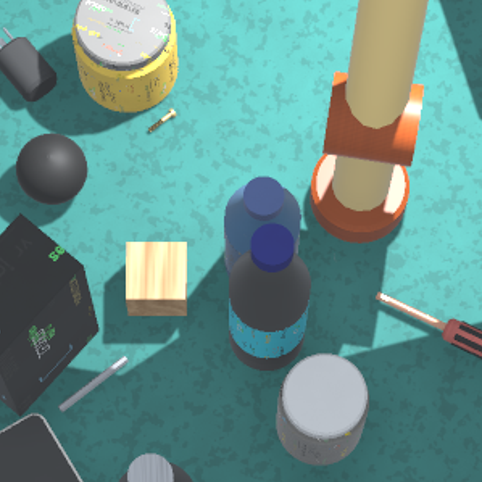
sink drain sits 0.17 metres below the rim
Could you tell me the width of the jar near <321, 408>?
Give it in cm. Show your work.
Distance from the camera ≈ 141.7 cm
Edges: (279, 398), (365, 420)
Size in pixels = √((365 − 279)² + (420 − 398)²) = 89 px
Focal length ≈ 1930 px
Physical size = distance from the camera × size in pixels ÷ focal length = 141.7 × 89 ÷ 1930 = 6.5 cm
